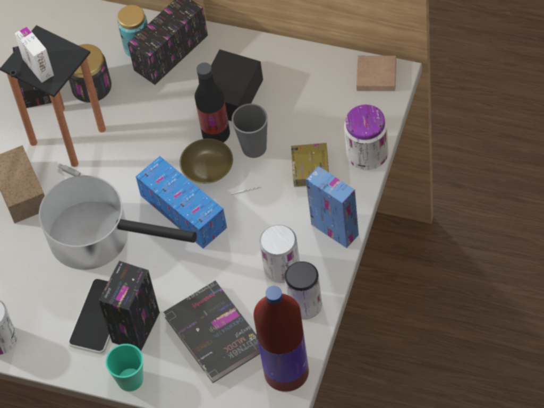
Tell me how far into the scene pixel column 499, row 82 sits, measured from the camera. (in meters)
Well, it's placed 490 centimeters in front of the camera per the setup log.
4.9 metres

